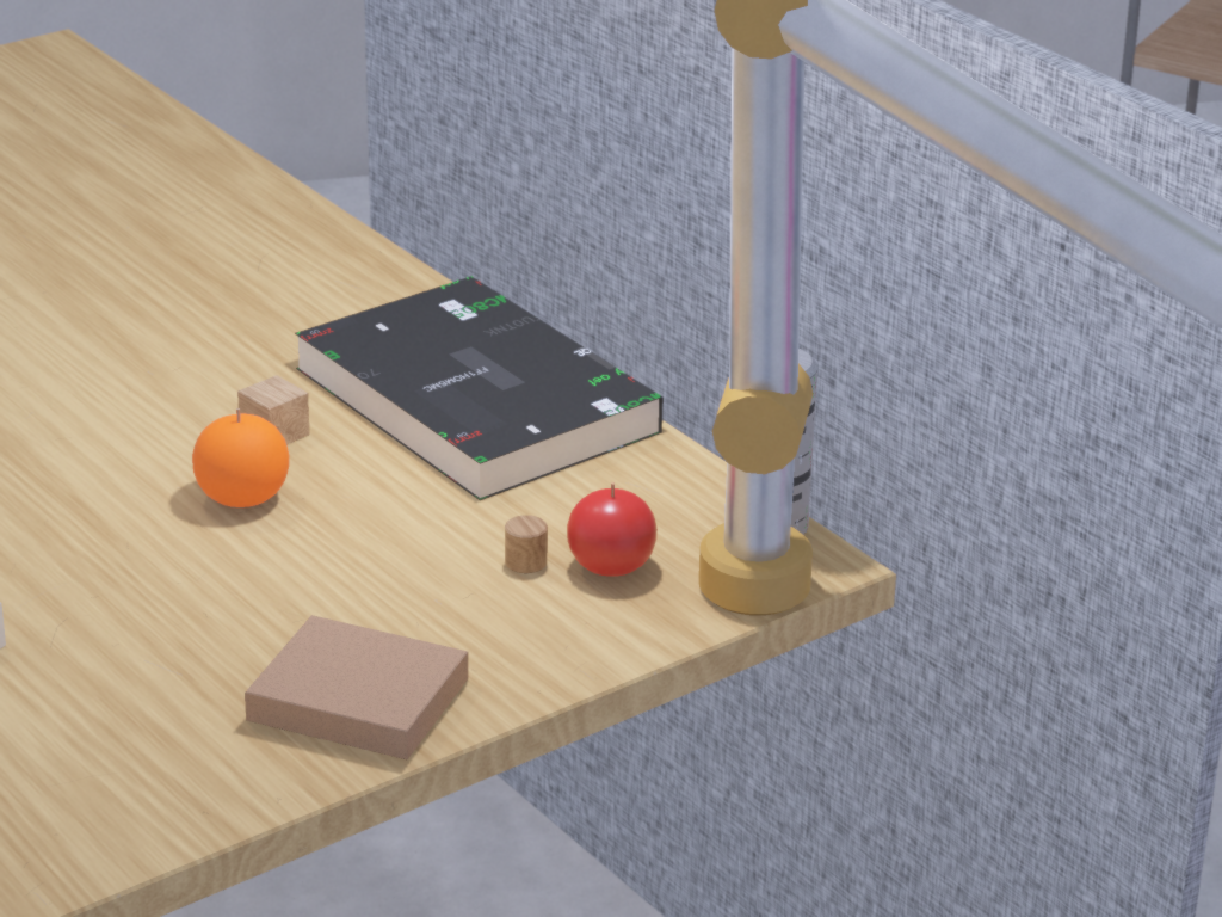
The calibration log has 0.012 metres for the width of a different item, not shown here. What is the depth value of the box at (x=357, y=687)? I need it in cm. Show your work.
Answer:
True size ≈ 11.6 cm
Edge pixels: (269, 664), (445, 707)
Size in pixels = √((445 − 269)² + (707 − 664)²) = 181 px
Focal length ≈ 2940 px
Depth = focal length × true size ÷ size in pixels = 2940 × 11.6 ÷ 181 = 188.4 cm
